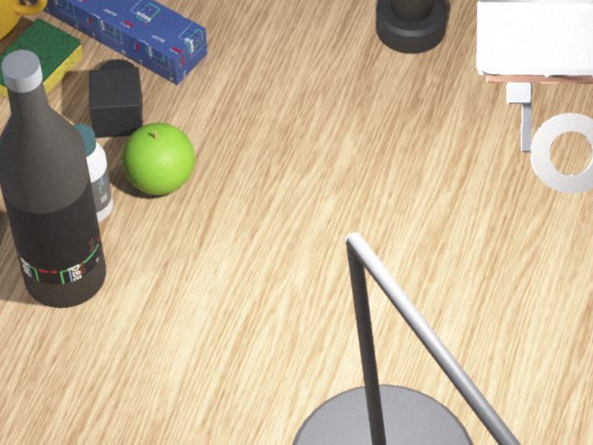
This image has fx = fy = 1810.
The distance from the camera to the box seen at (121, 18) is 1.81 metres.
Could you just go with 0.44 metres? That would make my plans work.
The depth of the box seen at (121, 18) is 1.81 metres.
